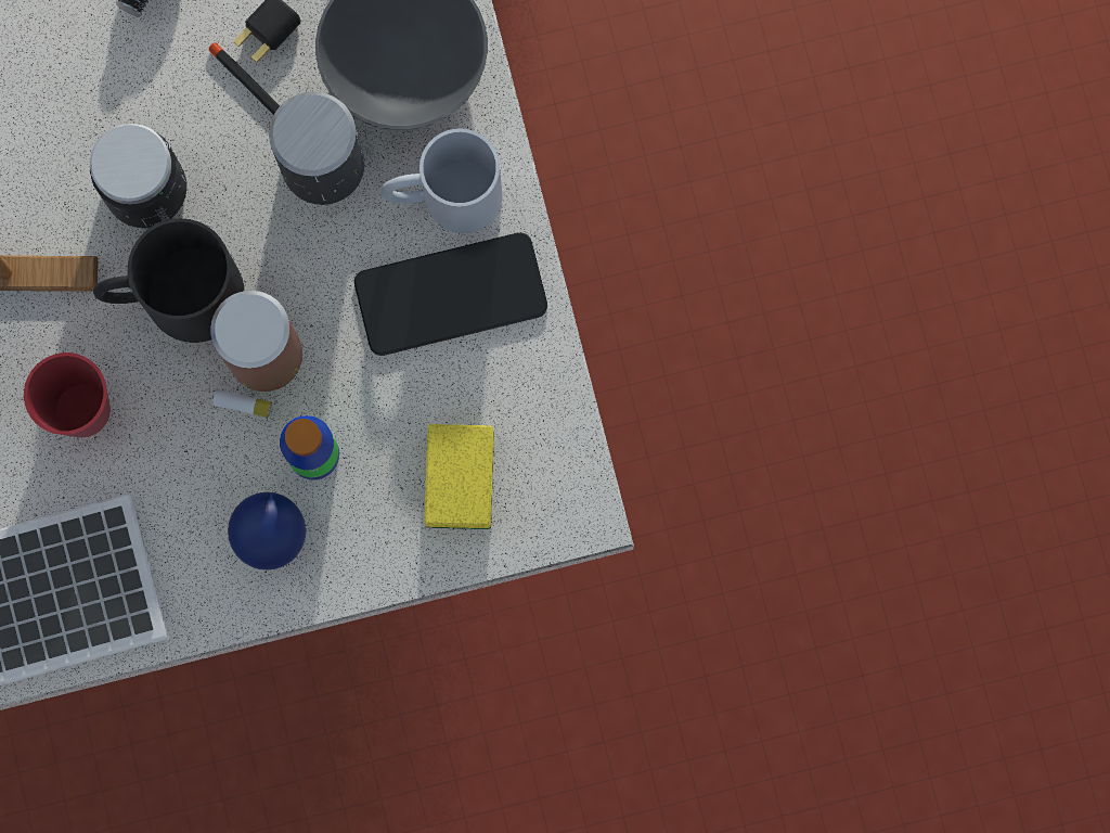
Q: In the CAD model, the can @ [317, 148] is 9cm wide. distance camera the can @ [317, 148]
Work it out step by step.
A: Physical size ≈ 9.0 cm (given)
Endpoints: (276, 161), (357, 135)
Apparent size = √((357 - 276)² + (161 - 135)²) = 85 px
Focal length ≈ 2760 px
Depth = focal length × physical size / apparent size = 2760 × 9.0 / 85 = 292.2 cm
